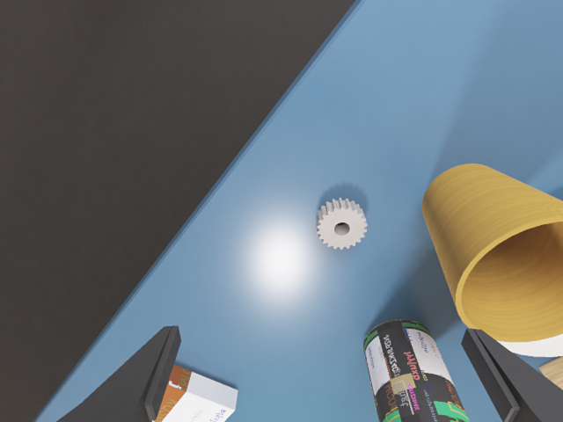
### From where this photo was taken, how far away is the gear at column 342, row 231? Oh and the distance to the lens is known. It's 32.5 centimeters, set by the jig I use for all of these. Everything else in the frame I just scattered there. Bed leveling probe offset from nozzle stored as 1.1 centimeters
32.5 centimeters

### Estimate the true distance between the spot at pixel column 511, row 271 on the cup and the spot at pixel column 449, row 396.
12.8 centimeters

